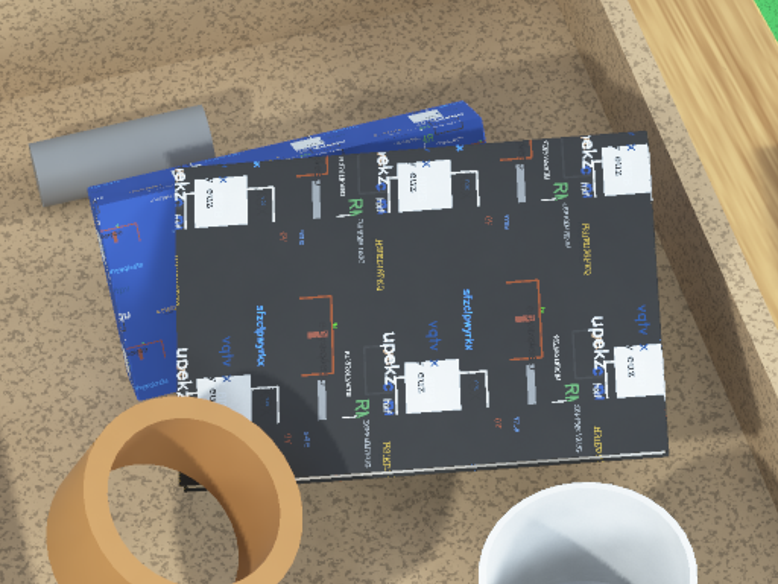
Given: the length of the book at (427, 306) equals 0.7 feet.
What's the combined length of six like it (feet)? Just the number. 4.2
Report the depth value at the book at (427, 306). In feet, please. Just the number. 4.3
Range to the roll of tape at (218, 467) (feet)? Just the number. 4.2
